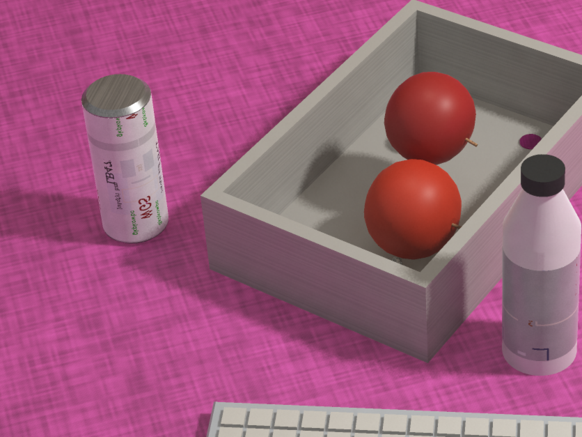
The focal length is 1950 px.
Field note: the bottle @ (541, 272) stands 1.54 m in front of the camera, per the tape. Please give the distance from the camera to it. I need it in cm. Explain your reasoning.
Depth = 154.0 cm (as stated)
No estimate is needed, so the answer is 154.0 cm.
